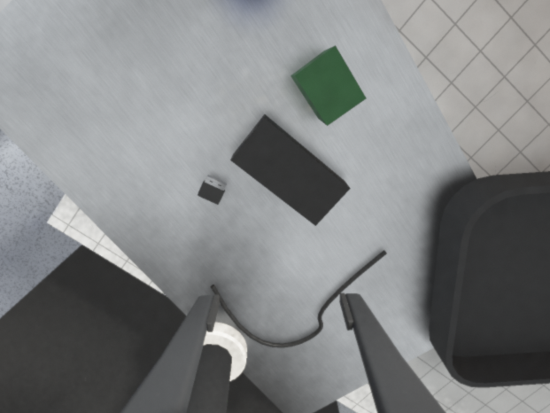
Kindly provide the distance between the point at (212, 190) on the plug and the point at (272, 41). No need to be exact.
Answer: 0.17 m
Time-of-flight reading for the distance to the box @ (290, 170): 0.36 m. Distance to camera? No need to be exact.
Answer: 0.36 m
